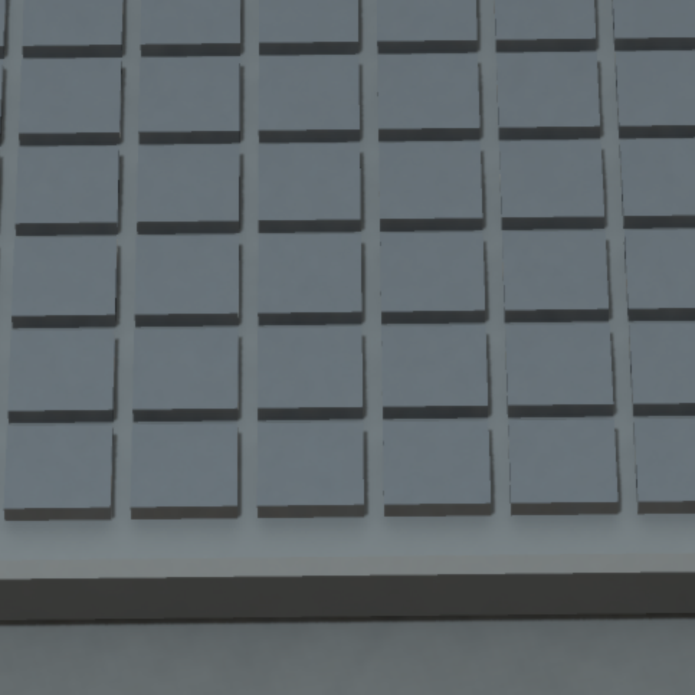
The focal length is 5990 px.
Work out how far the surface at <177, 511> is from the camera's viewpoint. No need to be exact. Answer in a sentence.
That's 0.9 m.
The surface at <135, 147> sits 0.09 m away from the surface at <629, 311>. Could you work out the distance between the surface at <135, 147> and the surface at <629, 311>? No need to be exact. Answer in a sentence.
The stated value is 0.09 m.
